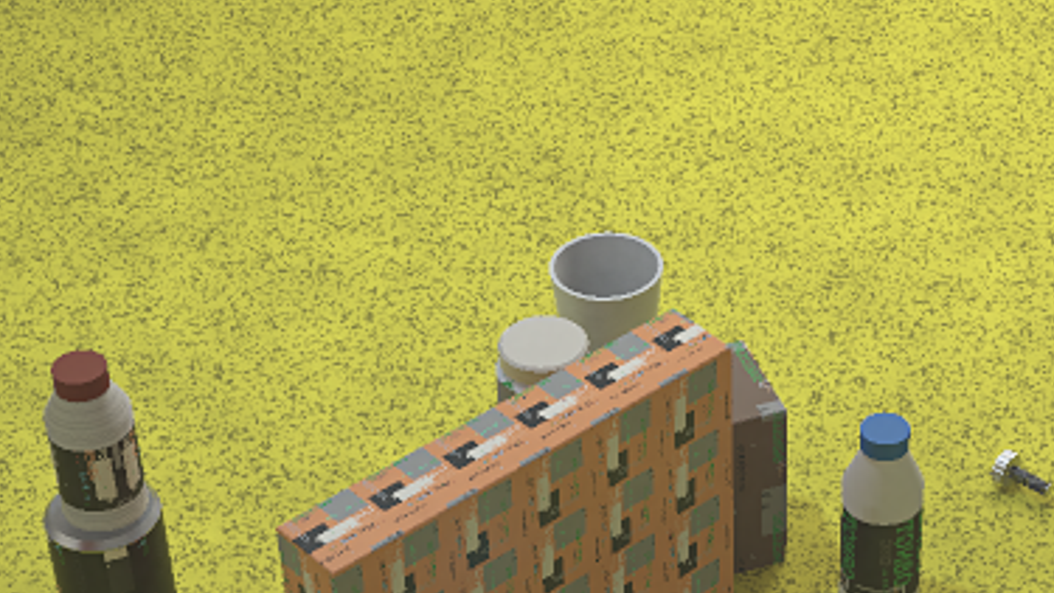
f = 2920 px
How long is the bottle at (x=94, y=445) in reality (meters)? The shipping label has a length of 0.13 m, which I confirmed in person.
0.1 m
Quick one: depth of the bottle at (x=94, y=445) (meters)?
1.59 m
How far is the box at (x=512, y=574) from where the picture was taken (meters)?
1.63 m
